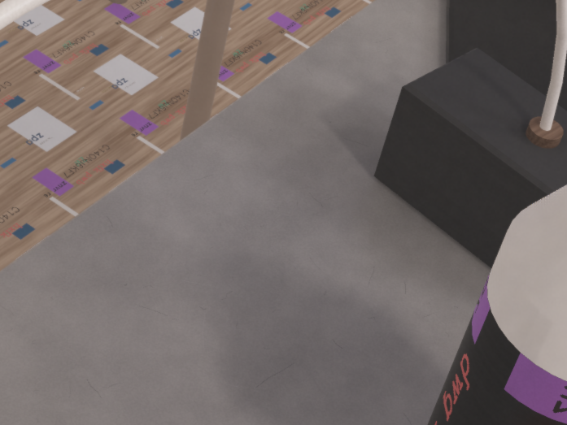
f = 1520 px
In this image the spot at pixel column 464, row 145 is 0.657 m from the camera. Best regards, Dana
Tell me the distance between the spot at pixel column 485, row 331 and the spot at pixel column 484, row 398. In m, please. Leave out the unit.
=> 0.023
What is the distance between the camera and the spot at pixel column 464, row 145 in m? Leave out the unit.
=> 0.657
